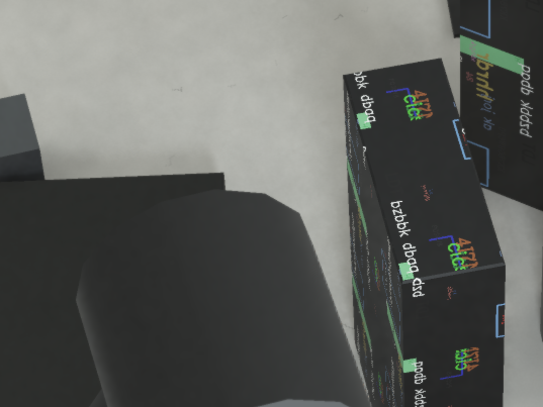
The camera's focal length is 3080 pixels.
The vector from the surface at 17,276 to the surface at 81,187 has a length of 0.051 m.
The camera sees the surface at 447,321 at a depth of 1.07 m.
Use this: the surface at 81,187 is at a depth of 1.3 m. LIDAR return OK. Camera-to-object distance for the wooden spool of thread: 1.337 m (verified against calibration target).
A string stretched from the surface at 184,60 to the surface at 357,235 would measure 0.214 m.
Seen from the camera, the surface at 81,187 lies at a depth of 1.3 m.
